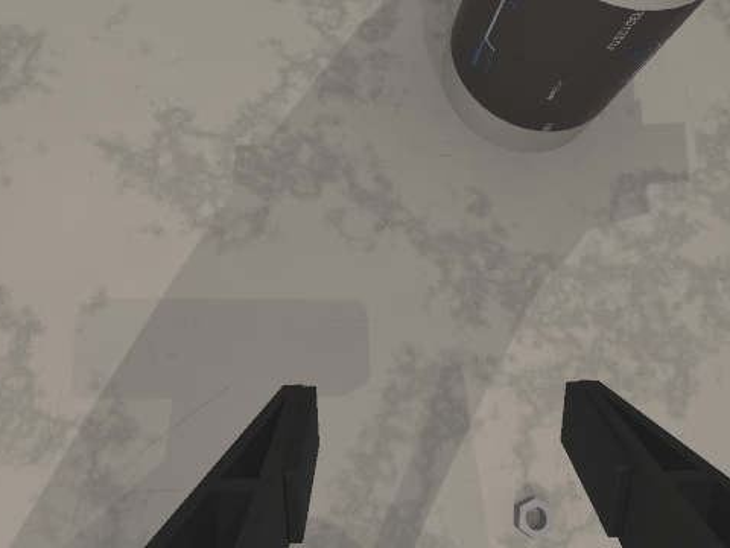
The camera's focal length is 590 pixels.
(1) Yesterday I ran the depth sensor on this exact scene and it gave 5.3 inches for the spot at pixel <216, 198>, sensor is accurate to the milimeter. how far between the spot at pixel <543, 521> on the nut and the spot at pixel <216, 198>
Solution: 3.9 inches
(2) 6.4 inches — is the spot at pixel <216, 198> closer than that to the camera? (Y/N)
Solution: Y
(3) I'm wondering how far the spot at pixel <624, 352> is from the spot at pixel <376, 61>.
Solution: 3.6 inches
